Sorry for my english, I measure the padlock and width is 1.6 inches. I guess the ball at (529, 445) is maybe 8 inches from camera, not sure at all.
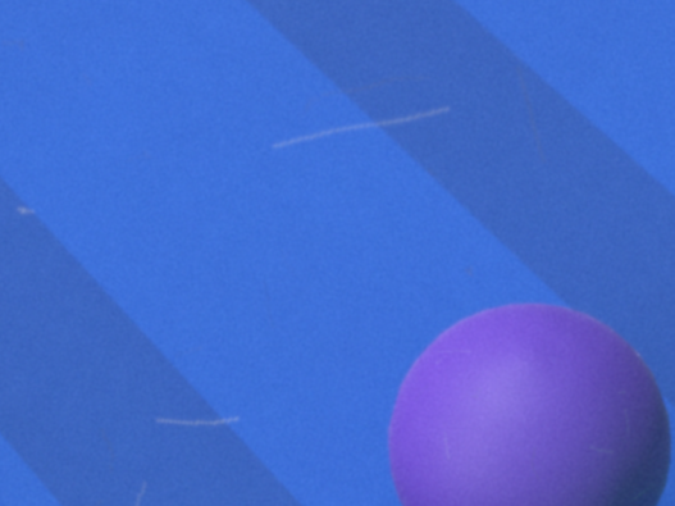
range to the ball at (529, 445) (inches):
10.6
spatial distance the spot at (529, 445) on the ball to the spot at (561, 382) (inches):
0.3
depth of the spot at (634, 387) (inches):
10.8
